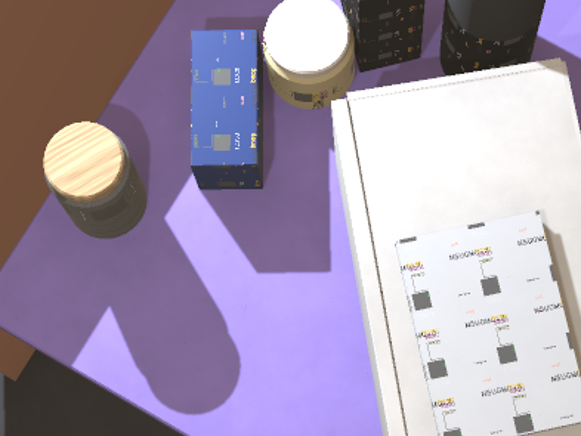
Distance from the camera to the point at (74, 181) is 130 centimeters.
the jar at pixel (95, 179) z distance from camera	130 centimeters
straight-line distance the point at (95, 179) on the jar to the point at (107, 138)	3 centimeters
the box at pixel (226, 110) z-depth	136 centimeters
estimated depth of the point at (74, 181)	130 centimeters
